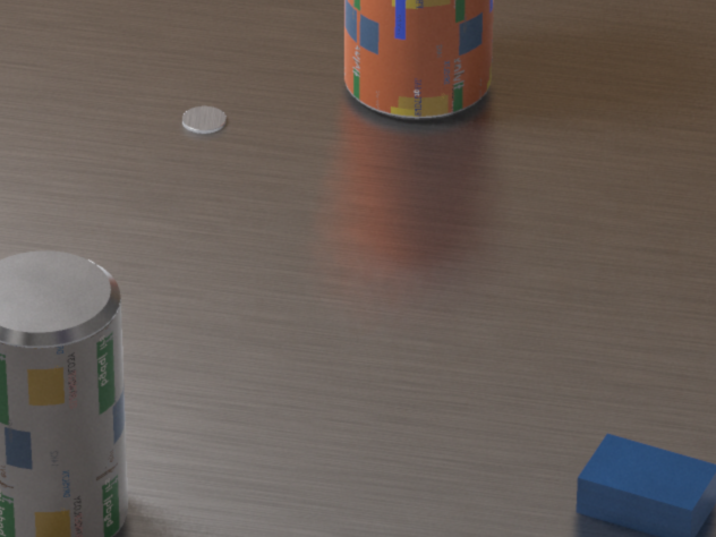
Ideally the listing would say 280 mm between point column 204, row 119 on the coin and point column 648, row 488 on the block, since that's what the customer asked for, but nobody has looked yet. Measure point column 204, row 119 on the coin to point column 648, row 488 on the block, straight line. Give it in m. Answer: 0.37
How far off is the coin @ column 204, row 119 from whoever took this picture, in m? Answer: 2.06
